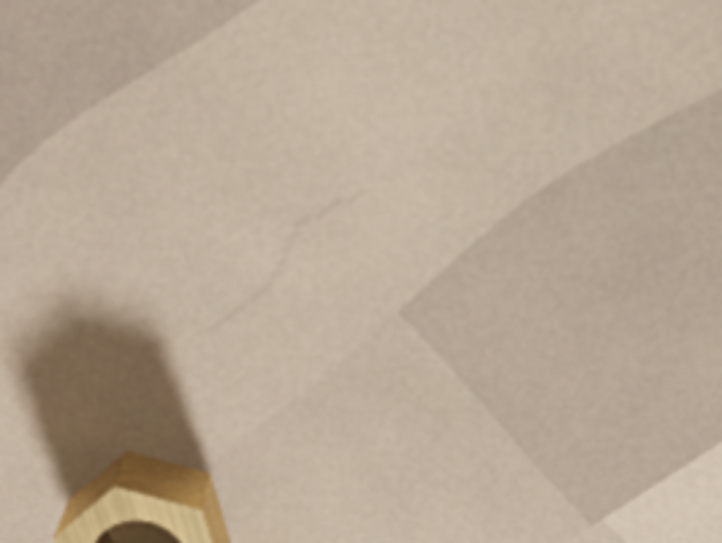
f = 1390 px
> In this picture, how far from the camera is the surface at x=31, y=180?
14.4 centimeters
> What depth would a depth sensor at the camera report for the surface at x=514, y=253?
14.6 centimeters
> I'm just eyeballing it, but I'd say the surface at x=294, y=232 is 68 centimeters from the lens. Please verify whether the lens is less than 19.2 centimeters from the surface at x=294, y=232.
yep
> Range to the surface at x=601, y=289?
14.7 centimeters
